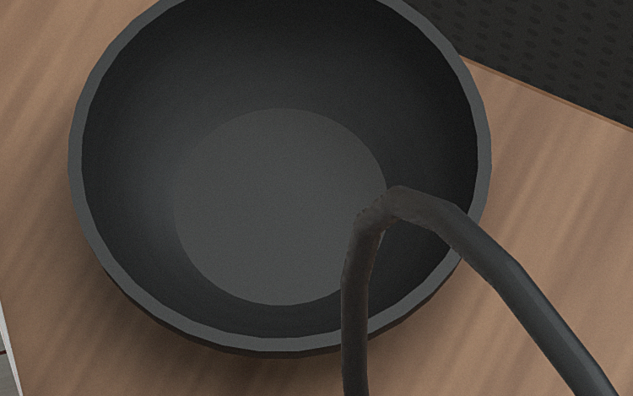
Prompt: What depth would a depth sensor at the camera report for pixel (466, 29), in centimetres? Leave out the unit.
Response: 115.2

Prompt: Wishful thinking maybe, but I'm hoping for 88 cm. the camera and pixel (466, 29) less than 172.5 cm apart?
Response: yes

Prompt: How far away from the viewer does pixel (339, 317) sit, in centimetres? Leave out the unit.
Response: 59.3

